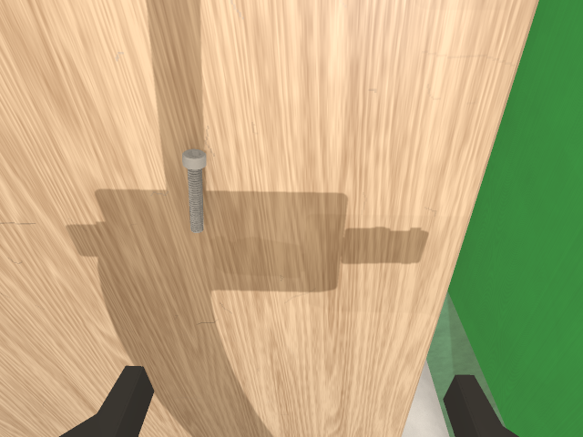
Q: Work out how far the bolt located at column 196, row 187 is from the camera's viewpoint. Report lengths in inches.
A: 5.6 inches
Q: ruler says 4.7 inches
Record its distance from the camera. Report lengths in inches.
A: 4.7 inches
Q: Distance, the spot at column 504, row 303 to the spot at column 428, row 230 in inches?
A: 25.7 inches
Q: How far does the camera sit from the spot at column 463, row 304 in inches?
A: 33.2 inches
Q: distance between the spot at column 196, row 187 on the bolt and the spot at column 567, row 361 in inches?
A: 24.1 inches
